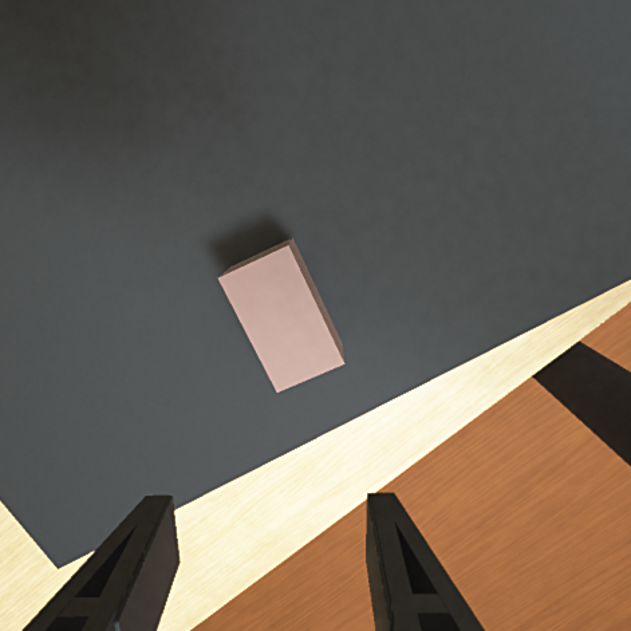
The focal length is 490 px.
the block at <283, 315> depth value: 294 mm.
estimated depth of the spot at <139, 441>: 364 mm.
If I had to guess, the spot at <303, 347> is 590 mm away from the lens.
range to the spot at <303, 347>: 299 mm.
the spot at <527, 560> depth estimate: 1137 mm.
